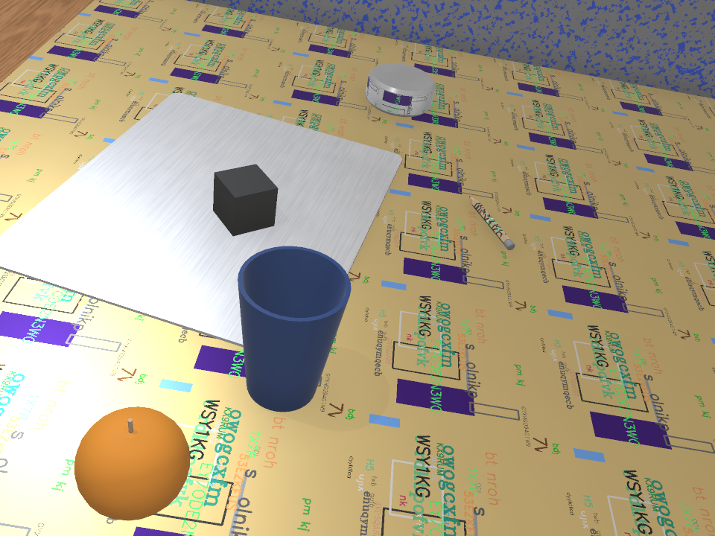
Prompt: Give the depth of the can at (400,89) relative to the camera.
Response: Looks like 84.4 cm.

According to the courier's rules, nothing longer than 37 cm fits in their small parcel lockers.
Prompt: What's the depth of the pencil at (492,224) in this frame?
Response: Approximately 70.3 cm.

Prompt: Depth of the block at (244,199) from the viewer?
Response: Around 61.2 cm.

